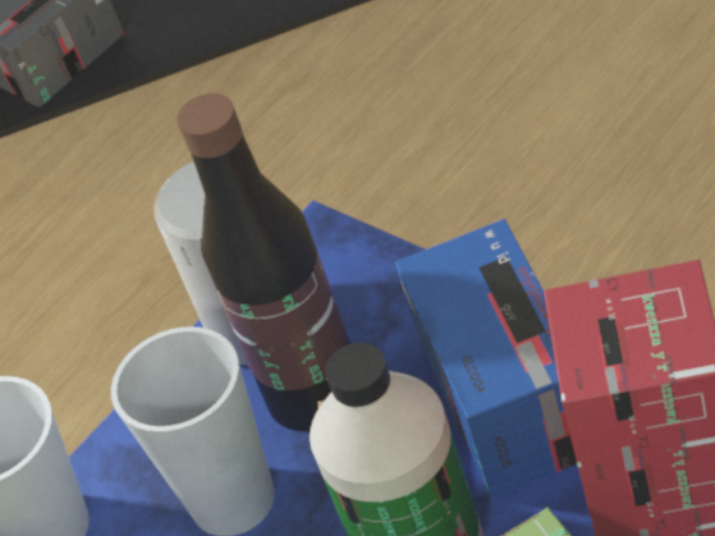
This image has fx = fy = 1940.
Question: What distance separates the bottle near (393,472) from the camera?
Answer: 955 mm

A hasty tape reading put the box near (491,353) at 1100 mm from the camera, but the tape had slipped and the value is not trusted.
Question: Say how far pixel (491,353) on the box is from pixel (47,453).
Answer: 247 mm

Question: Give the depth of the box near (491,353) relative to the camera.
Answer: 1043 mm

